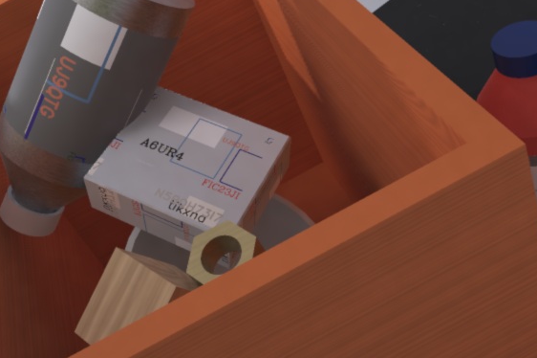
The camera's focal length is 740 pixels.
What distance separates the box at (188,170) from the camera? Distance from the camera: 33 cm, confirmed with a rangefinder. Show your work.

Depth ≈ 33.0 cm (your figure)
Answer: 33.0 cm
